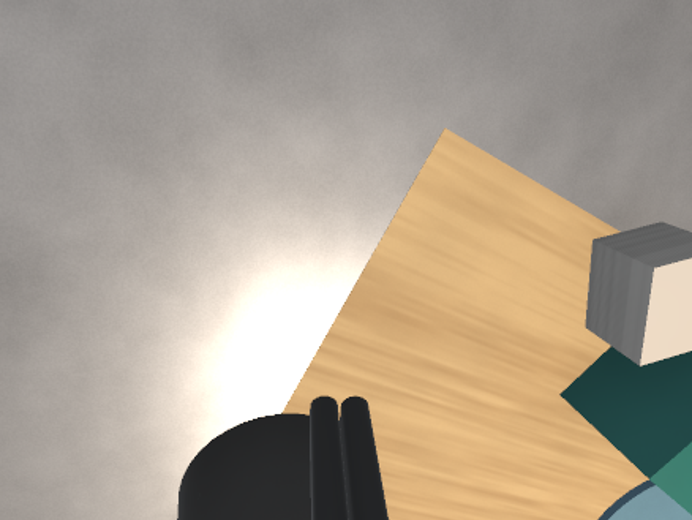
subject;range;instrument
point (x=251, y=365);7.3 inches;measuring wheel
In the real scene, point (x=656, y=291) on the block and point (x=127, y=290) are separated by 7.6 inches, point to point.
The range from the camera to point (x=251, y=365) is 7.3 inches.
